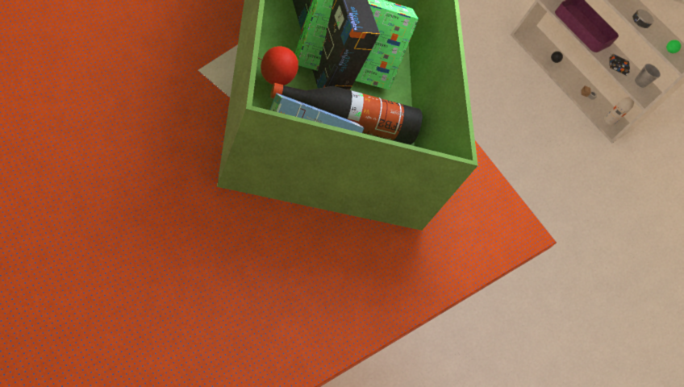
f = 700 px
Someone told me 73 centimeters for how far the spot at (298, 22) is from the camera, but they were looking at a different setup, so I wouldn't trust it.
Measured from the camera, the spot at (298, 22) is 155 centimeters away.
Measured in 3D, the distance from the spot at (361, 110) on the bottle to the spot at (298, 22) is 31 centimeters.
